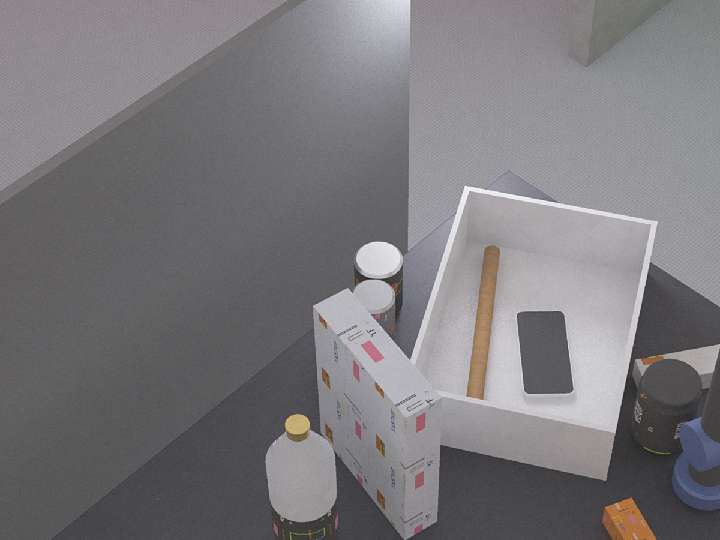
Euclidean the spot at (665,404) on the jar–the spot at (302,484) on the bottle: 54 cm
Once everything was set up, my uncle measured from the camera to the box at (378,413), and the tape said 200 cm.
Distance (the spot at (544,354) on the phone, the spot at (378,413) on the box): 42 cm
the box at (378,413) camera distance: 200 cm
